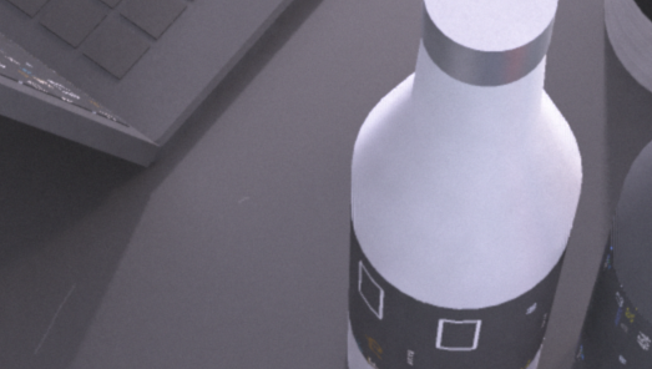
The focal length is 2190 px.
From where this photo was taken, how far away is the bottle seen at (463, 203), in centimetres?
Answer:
54 cm.
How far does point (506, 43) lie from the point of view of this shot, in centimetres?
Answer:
48 cm.
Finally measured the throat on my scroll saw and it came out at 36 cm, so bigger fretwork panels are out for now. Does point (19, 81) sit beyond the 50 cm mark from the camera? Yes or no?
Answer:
Yes.
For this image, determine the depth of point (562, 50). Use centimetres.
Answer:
74 cm.
